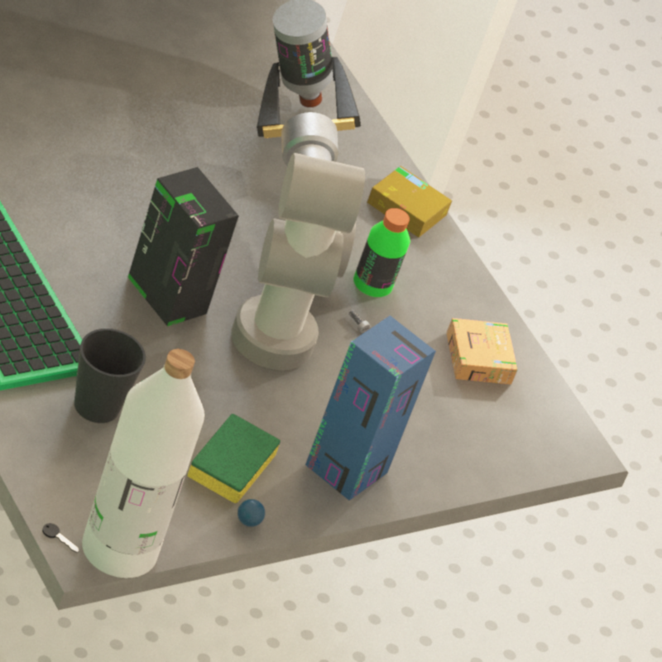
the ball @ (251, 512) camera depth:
3.89 meters.
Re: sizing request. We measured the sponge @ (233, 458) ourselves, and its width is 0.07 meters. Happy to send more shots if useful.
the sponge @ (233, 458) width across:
0.07 meters.
